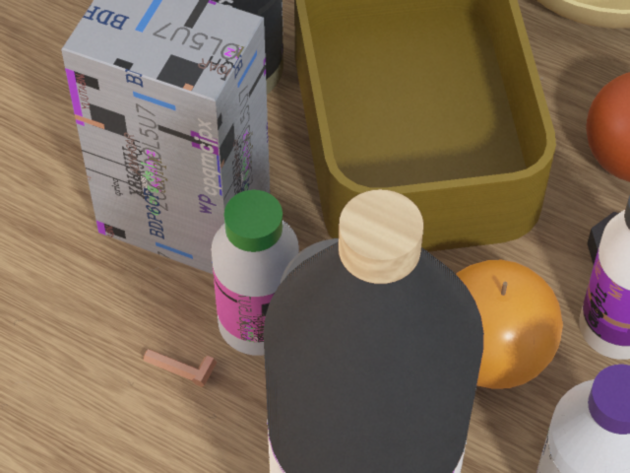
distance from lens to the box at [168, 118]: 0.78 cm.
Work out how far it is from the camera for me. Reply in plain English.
About 80.3 cm, going by the photo. Is 0.78 cm a typo?
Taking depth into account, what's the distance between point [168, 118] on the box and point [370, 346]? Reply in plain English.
Approximately 25.7 cm.
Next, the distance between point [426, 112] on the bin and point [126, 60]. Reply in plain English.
Approximately 25.2 cm.
